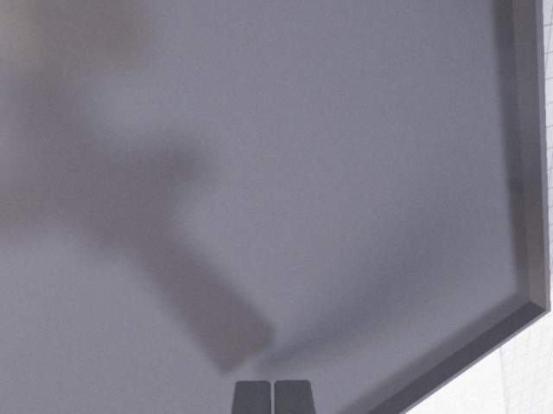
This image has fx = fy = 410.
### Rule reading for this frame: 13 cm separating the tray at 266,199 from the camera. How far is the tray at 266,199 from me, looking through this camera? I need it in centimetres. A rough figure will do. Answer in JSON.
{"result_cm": 13}

